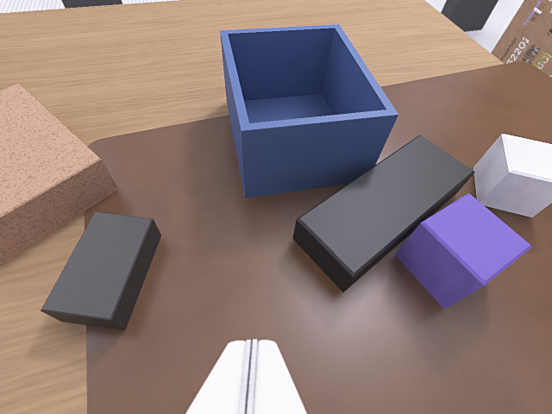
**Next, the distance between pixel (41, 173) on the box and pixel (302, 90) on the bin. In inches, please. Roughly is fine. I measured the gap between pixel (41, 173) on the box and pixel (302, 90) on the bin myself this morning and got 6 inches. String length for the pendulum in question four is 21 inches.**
6 inches

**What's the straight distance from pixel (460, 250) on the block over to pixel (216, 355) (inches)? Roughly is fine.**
4 inches

